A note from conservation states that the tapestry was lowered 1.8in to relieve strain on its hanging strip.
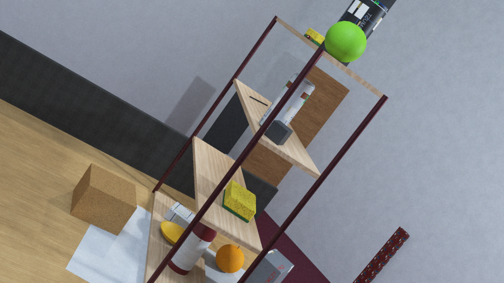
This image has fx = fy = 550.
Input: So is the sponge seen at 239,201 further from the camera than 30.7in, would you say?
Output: Yes.
